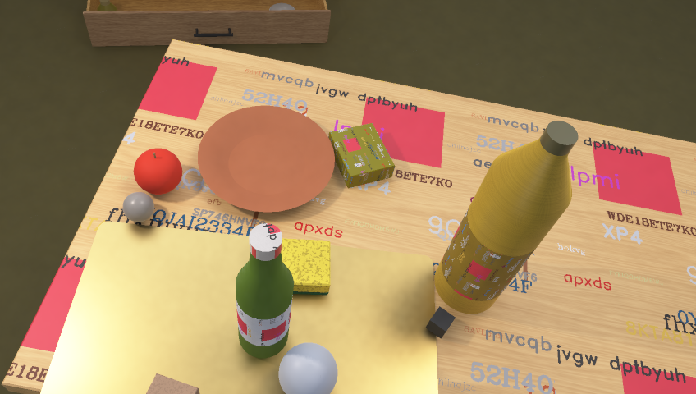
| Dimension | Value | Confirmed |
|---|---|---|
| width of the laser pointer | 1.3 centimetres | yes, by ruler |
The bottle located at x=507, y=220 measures 8.6 centimetres across.
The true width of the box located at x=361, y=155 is 7.6 centimetres.
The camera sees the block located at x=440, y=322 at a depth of 73.6 centimetres.
